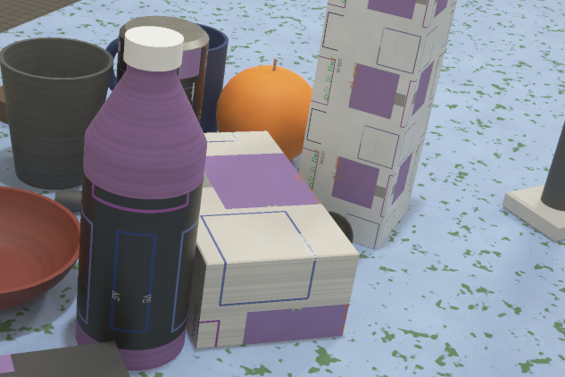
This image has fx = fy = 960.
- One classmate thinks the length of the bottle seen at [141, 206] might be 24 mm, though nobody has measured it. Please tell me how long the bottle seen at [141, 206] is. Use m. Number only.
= 0.187
